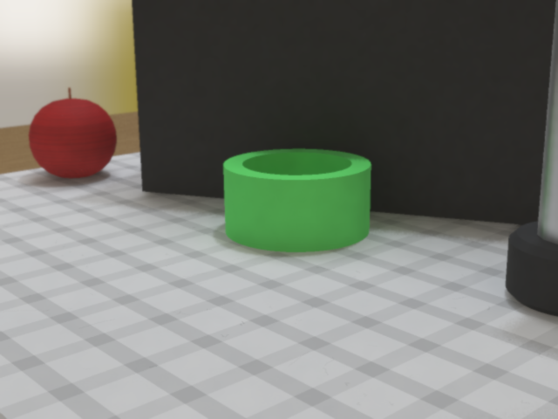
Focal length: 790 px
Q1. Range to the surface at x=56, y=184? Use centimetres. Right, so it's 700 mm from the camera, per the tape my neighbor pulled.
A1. 70 cm.

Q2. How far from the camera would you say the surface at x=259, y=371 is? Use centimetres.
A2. About 35.2 cm.

